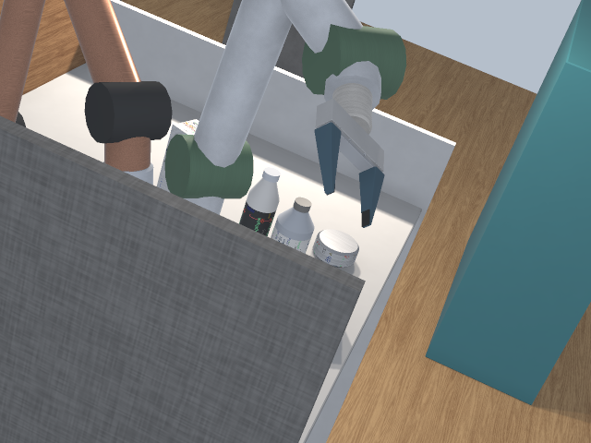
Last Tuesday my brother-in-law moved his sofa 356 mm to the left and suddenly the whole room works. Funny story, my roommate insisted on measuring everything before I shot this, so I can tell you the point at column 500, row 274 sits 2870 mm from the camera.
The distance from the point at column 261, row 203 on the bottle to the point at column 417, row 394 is 1459 mm.
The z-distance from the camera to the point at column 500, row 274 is 2870 mm.
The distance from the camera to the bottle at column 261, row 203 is 1635 mm.
